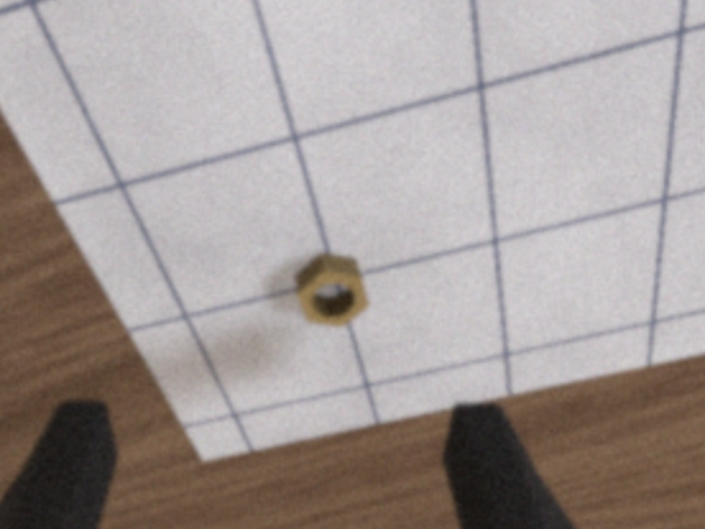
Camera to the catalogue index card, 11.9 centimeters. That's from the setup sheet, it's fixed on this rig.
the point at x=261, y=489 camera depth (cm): 20.6
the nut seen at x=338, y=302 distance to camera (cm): 15.7
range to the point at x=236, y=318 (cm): 16
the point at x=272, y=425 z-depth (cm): 18.7
